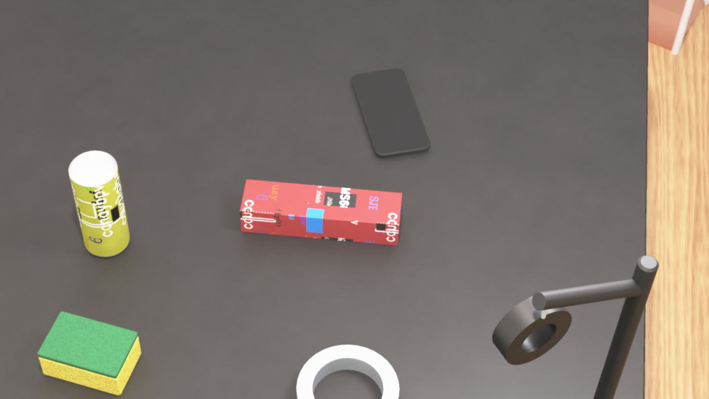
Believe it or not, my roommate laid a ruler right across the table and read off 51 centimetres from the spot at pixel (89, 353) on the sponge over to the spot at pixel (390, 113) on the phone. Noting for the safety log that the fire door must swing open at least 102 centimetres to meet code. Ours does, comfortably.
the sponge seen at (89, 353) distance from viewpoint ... 134 centimetres
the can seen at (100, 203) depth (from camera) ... 140 centimetres
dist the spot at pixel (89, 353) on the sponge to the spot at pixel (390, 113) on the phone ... 51 centimetres
